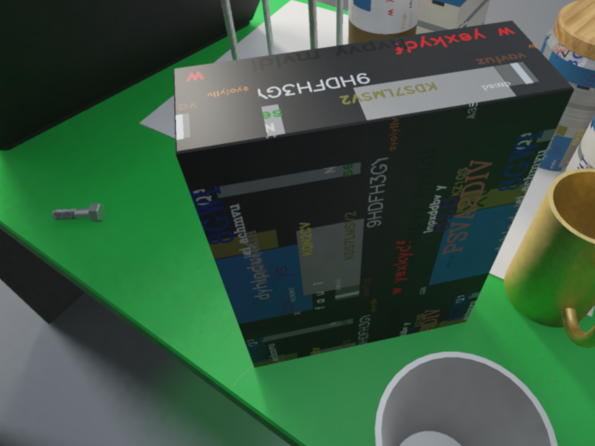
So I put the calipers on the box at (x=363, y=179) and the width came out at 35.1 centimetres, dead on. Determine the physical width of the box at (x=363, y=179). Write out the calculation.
Real size = 35.1 cm (as stated)
So the width is 35.1 cm.
